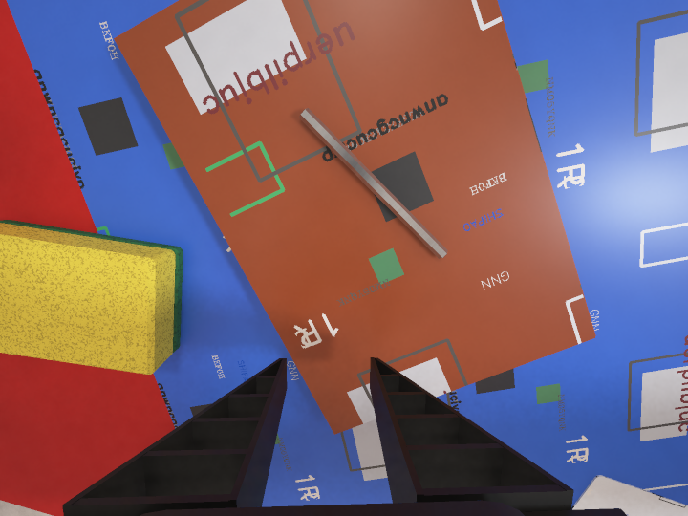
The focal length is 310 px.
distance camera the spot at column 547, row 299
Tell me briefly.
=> 5.7 inches or so.
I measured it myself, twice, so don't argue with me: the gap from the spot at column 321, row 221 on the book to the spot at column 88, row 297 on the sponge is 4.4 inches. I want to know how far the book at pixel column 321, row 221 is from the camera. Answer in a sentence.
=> The depth is 5.9 inches.
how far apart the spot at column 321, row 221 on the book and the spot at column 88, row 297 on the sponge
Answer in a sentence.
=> It comes to 4.4 inches.
